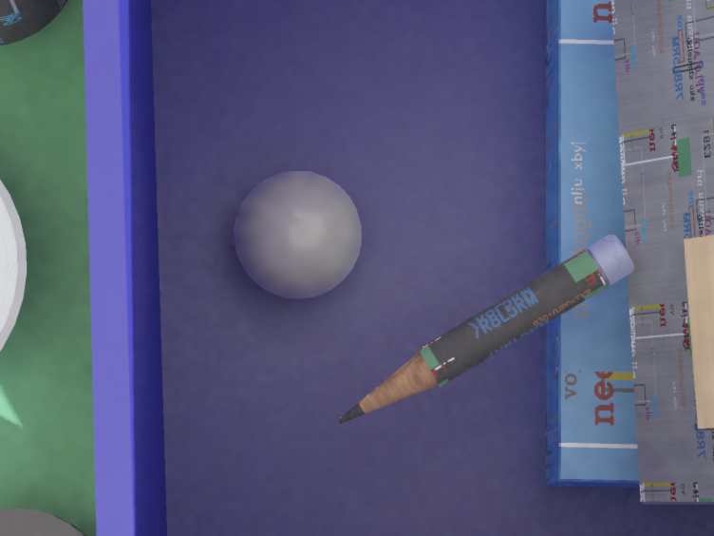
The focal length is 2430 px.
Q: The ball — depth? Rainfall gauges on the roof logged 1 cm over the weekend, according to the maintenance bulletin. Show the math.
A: Actual span ≈ 4.2 cm
Opposite edges: (234, 235), (361, 235)
Span in pixels = 361 − 234 = 127 px
Distance from the camera = focal length × actual span / span in pixels = 2430 × 4.2 / 127 = 80.4 cm
